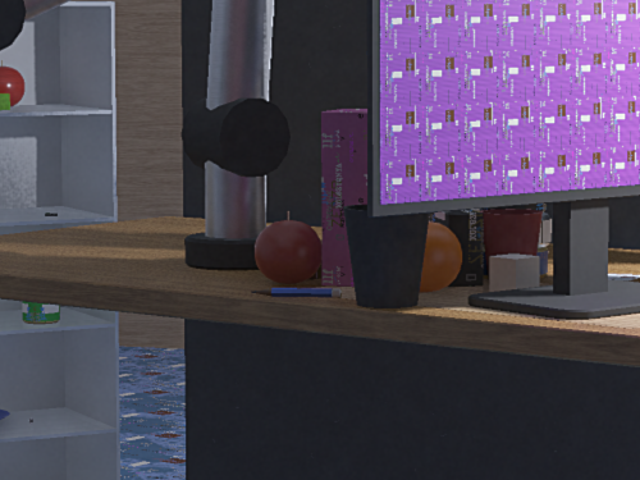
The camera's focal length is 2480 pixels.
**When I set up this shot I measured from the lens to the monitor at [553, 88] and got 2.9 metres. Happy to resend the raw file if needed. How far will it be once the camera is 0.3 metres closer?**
2.6 metres

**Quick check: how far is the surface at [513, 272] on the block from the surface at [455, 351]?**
0.8 metres

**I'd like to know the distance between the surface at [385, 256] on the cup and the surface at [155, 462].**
3.06 metres

